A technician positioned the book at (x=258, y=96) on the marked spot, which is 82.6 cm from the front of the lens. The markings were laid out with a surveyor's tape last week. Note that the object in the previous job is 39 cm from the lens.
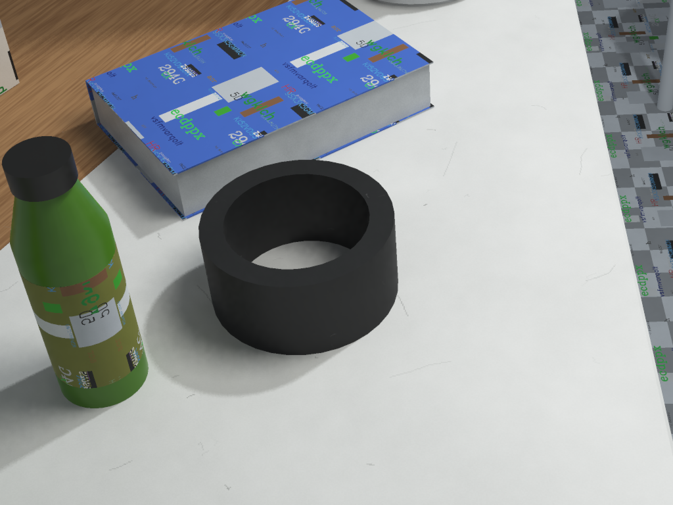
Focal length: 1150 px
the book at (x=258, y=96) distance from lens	82.6 cm
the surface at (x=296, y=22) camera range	90 cm
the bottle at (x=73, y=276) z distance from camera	60.3 cm
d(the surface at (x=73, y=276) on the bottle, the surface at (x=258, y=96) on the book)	26.8 cm
